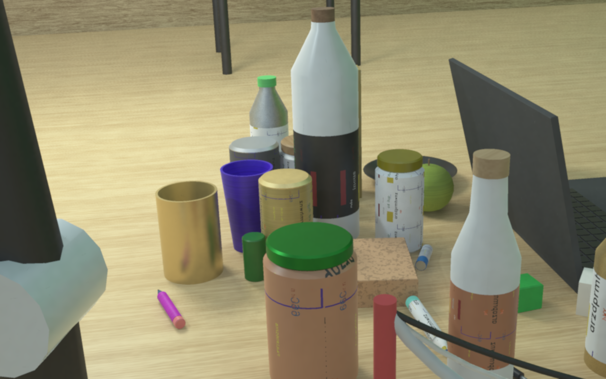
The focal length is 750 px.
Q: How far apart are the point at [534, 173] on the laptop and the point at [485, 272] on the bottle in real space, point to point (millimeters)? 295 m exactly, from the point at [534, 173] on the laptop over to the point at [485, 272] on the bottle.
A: 295 m can't be right. It looks like about 295 millimetres.
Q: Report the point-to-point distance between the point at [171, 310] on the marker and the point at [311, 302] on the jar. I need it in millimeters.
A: 244 millimetres
